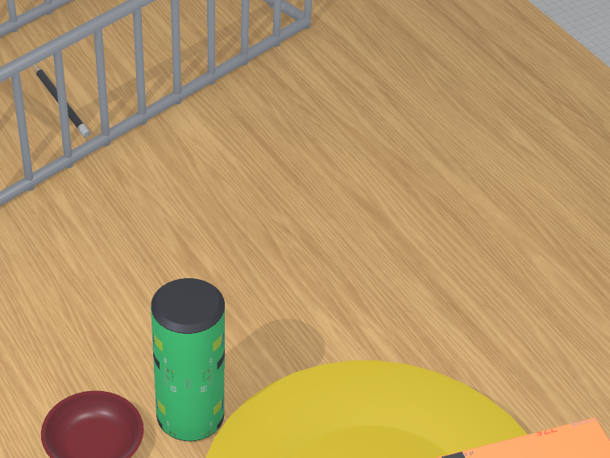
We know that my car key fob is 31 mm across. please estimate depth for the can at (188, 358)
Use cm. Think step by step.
Actual size ~ 5.2 cm
Endpoints: (153, 359), (224, 359)
Apparent size = 224 - 153 = 71 px
Focal length ~ 1370 px
Depth = focal length * actual size / apparent size = 1370 * 5.2 / 71 = 100.3 cm
